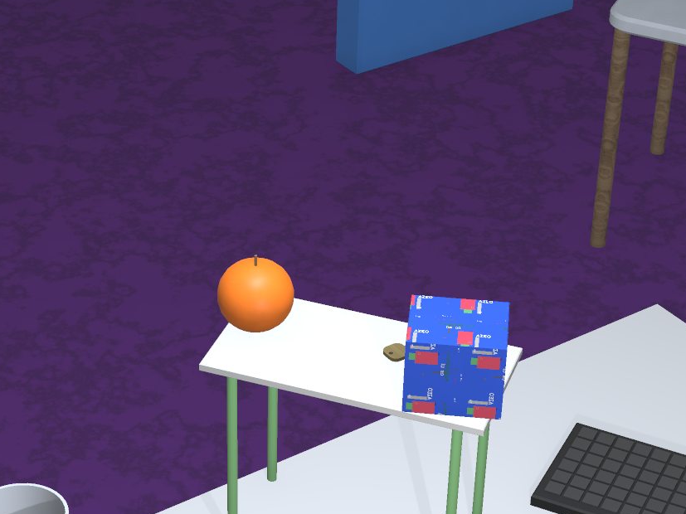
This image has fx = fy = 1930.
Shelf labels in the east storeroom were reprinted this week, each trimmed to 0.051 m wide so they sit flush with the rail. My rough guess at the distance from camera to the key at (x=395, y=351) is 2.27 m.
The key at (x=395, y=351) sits 1.69 m from the camera.
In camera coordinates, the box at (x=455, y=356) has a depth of 1.59 m.
